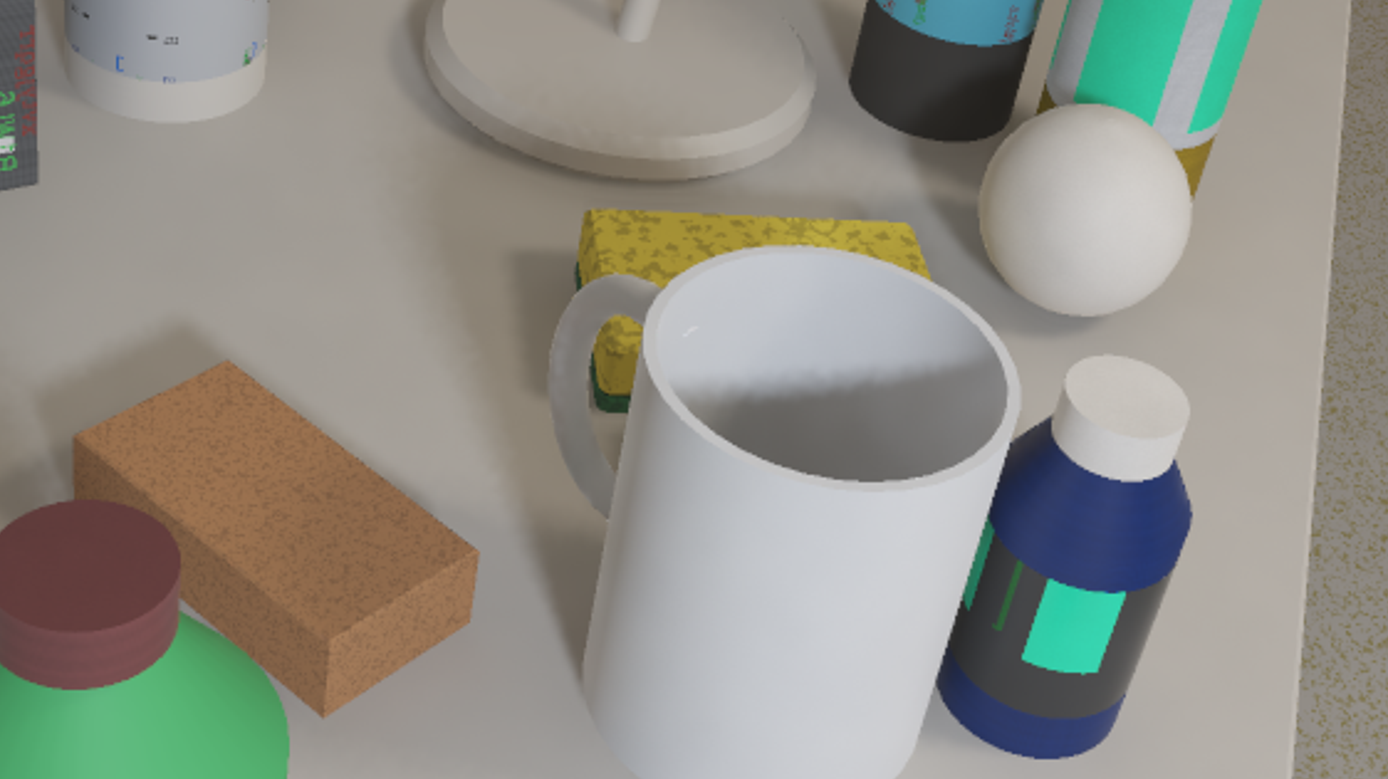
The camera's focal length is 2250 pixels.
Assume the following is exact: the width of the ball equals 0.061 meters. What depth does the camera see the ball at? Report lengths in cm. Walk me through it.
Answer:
Physical span: about 6.1 cm, as given
Endpoints: (981, 210), (1191, 210)
Span in pixels = 1191 - 981 = 210 px
Depth = focal length * physical span / span in pixels = 2250 * 6.1 / 210 = 65.4 cm
